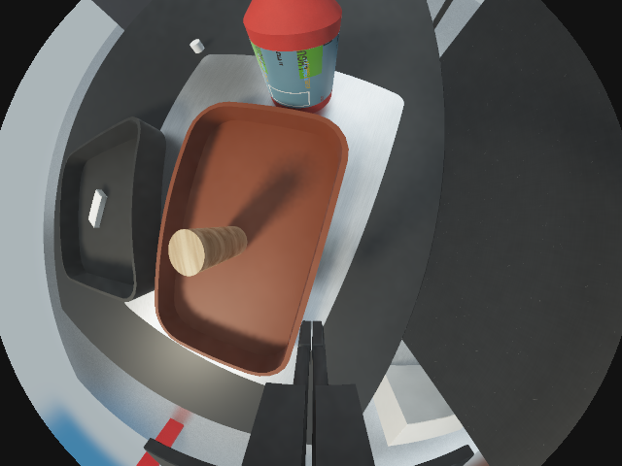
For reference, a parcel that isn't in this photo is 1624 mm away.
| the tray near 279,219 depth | 189 mm. |
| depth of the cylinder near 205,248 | 112 mm. |
